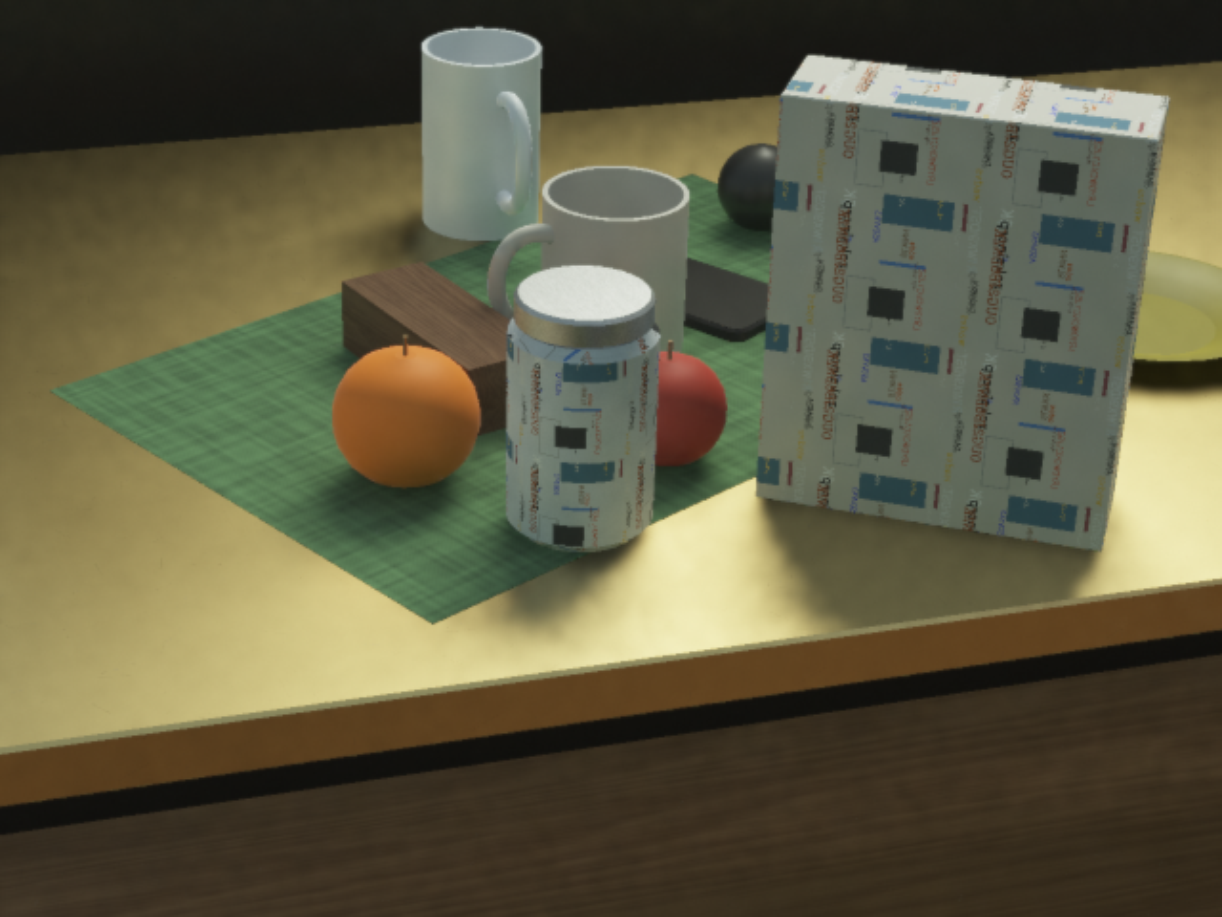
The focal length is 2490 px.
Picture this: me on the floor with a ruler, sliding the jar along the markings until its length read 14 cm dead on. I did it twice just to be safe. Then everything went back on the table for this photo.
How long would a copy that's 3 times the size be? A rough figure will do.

42 cm

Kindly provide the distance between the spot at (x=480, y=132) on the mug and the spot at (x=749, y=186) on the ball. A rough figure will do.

17 cm

